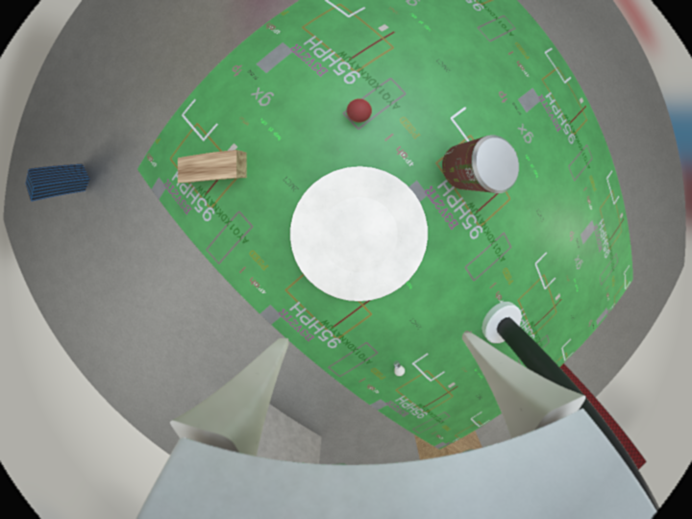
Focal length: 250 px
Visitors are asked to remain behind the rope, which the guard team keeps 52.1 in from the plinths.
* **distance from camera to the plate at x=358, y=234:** 15.1 in
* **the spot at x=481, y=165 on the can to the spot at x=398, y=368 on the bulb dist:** 15.2 in
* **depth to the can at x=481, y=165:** 9.9 in
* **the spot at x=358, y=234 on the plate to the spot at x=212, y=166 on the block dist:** 9.8 in
